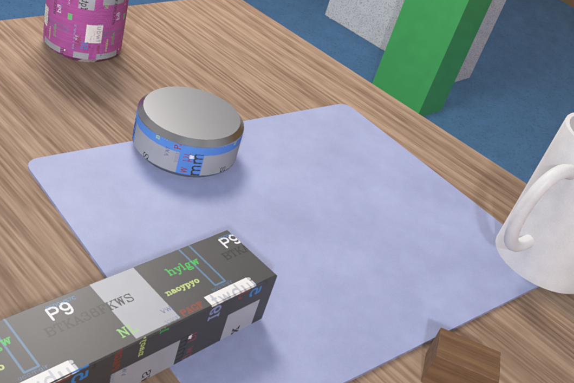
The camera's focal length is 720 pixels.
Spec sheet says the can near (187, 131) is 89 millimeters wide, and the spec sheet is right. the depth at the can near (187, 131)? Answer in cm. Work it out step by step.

True size = 8.9 cm (from the question)
Endpoints: (135, 121), (240, 142)
Size in the image = √((240 − 135)² + (142 − 121)²) = 107 px
Distance from the camera = focal length × true size ÷ size in the image = 720 × 8.9 ÷ 107 = 59.9 cm
